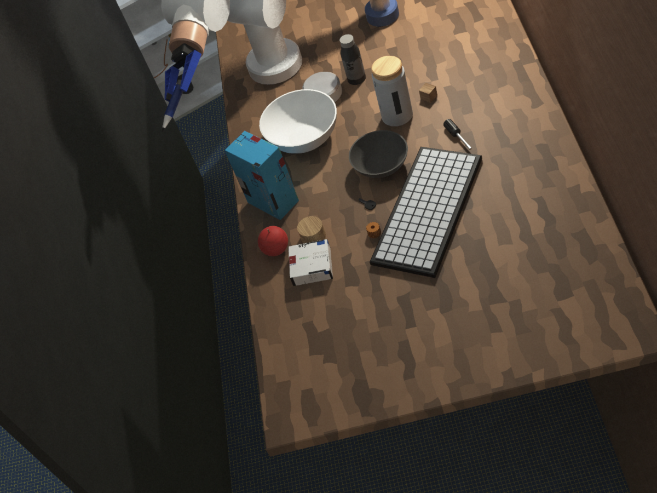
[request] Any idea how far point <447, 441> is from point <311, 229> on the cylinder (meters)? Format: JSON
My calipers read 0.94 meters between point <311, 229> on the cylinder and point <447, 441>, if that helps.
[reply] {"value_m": 0.94}
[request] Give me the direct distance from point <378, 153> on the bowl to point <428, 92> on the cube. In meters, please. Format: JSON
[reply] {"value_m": 0.17}
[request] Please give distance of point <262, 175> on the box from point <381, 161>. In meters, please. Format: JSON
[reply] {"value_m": 0.27}
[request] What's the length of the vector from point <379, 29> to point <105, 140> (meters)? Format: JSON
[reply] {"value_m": 0.69}
